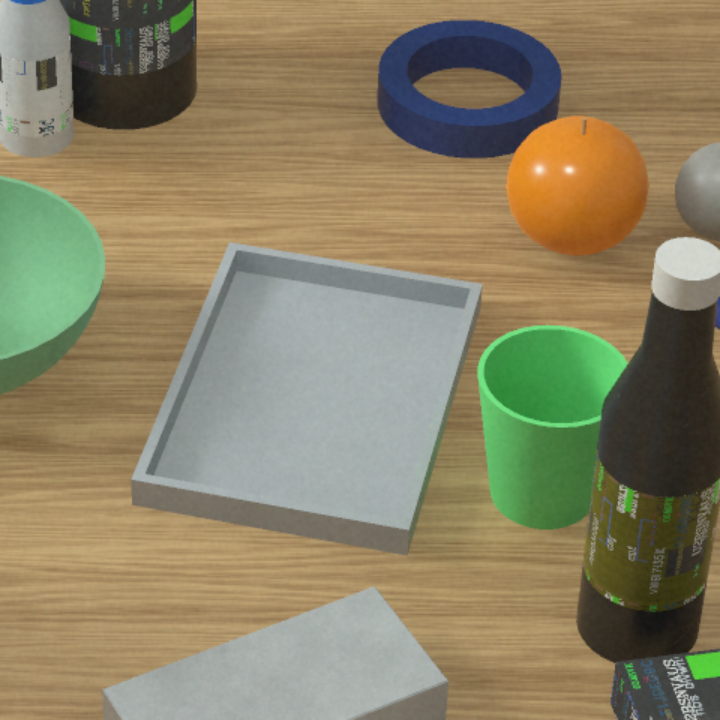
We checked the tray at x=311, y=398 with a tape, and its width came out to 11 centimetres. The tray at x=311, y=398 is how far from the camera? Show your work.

Physical span = 11.0 cm (as stated)
Endpoints: (177, 370), (445, 420)
Apparent span = sqrt((445 - 177)**2 + (420 - 370)**2) = 273 px
Focal length ~ 2790 px
Distance from the camera = focal length * physical span / apparent span = 2790 * 11.0 / 273 = 112.4 cm
